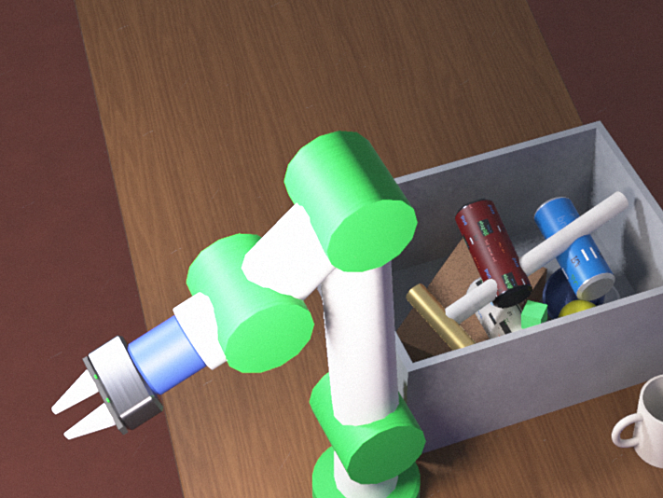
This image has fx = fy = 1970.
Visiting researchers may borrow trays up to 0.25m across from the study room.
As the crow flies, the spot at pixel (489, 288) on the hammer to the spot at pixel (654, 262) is 0.25m.
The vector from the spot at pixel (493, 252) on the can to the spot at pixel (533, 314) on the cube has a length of 0.09m.
